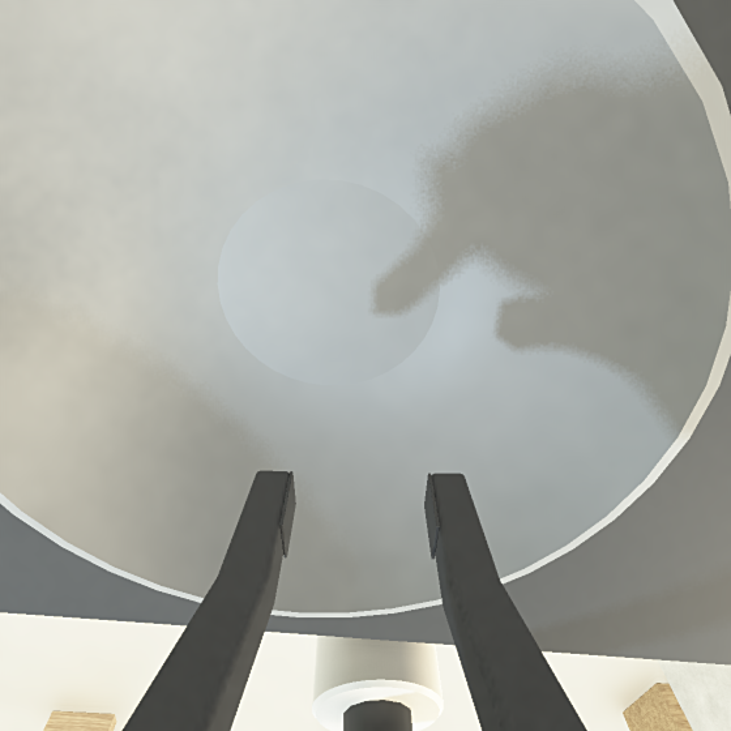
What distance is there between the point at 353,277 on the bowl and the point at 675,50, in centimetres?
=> about 9.9 centimeters
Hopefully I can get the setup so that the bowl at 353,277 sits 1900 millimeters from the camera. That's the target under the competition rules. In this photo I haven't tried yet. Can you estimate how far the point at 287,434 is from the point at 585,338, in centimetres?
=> about 11 centimeters
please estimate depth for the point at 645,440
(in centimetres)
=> about 11.8 centimeters
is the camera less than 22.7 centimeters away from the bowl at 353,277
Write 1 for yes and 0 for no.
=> 1
